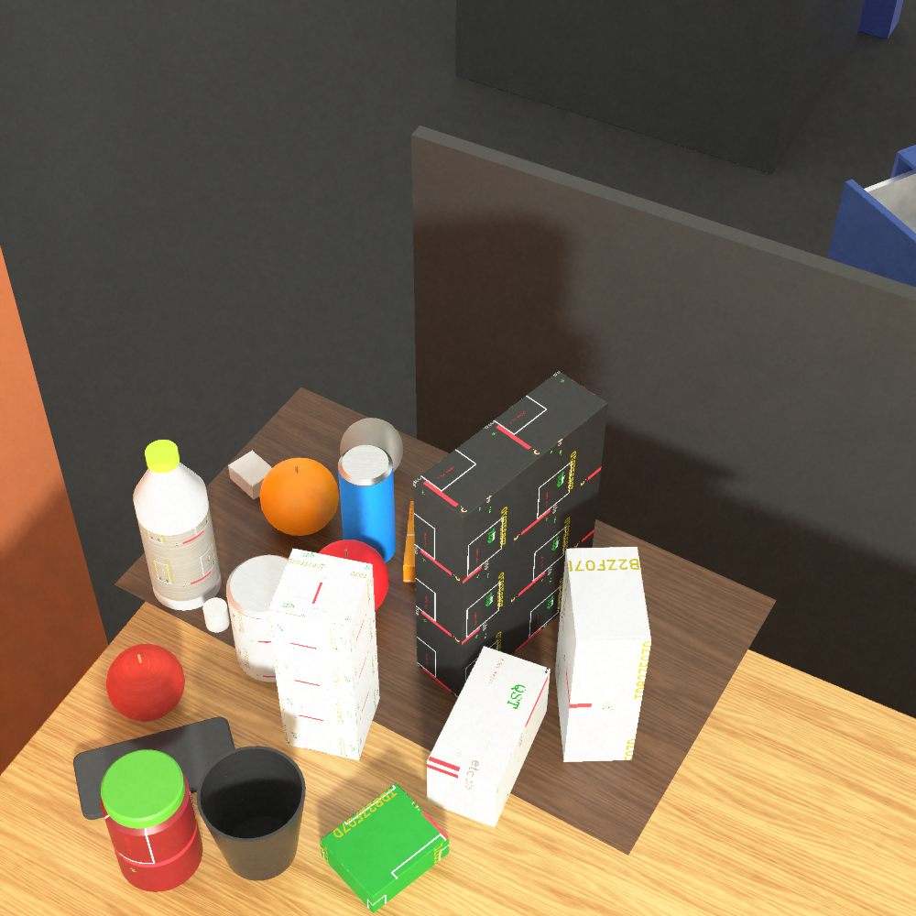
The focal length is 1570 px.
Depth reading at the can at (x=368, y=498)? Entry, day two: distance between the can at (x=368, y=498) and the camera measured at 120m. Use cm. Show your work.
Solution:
120m can't be right, so I'll go by the picture.
True size ≈ 5.2 cm
Opposite edges: (341, 505), (394, 503)
Apparent size = sqrt((394 - 341)^2 + (505 - 503)^2) = 53 px
Distance from the camera = focal length * true size / apparent size = 1570 * 5.2 / 53 = 154.0 cm
